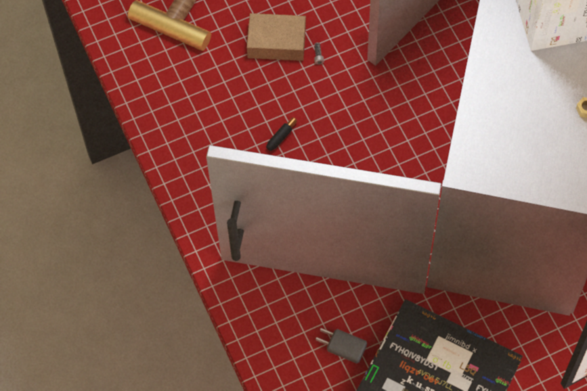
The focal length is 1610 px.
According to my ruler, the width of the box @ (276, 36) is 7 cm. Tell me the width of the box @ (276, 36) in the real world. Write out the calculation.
Real size = 7.0 cm (your figure)
Answer: 7.0 cm
